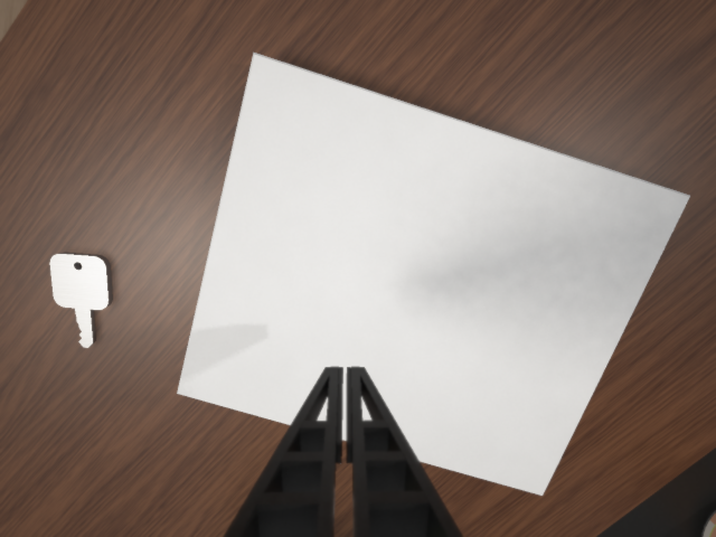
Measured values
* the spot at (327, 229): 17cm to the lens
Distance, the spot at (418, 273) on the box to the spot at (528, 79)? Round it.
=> I get 10cm.
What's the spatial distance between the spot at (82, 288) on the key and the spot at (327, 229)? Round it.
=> Straight line: 13cm.
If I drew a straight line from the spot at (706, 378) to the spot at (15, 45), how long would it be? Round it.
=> It comes to 37cm.
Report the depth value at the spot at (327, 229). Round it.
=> 17cm.
